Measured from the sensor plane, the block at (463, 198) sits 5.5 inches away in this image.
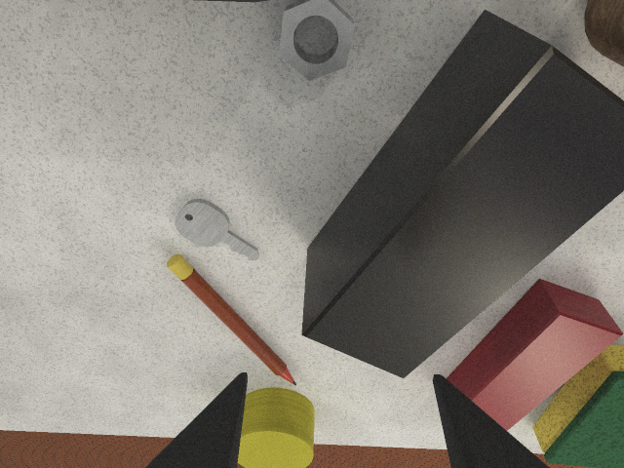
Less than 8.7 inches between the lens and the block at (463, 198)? Yep.
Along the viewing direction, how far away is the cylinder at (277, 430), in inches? 10.9 inches.
